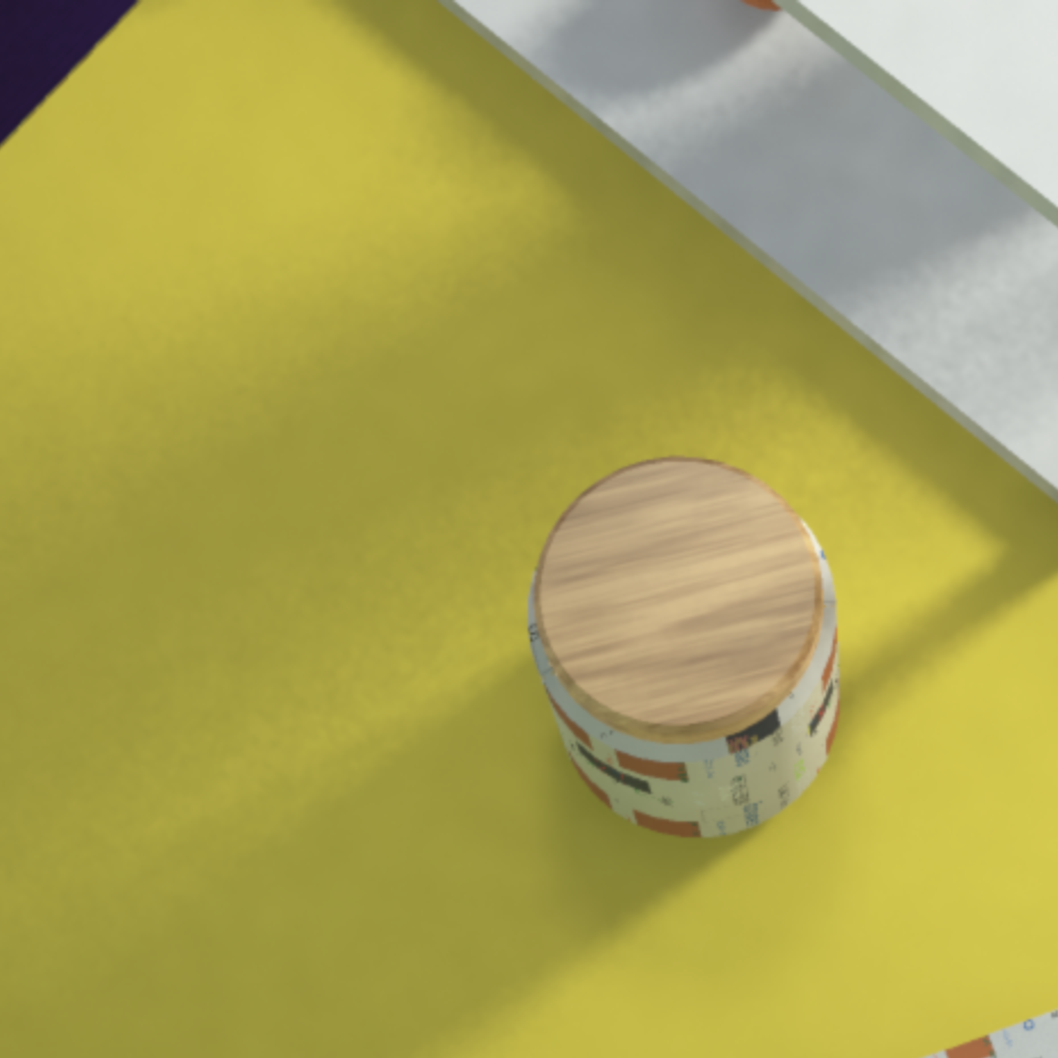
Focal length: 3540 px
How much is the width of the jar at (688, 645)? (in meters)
0.081
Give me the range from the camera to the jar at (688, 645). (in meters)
0.925
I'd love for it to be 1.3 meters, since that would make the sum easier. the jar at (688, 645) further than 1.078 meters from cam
No
